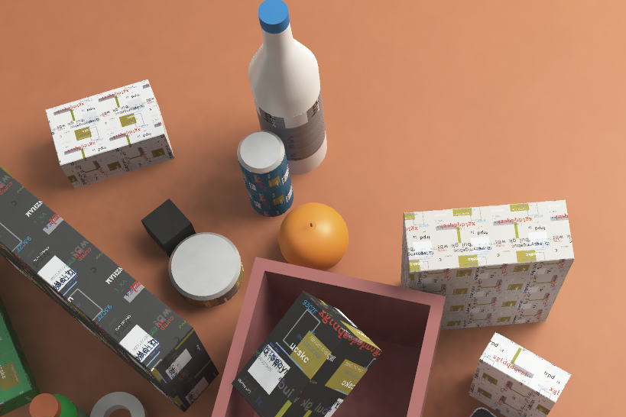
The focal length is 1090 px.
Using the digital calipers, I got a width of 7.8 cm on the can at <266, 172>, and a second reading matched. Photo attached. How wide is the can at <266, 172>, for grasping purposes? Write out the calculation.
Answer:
Real span = 7.8 cm (from the question)
So the width is 7.8 cm.
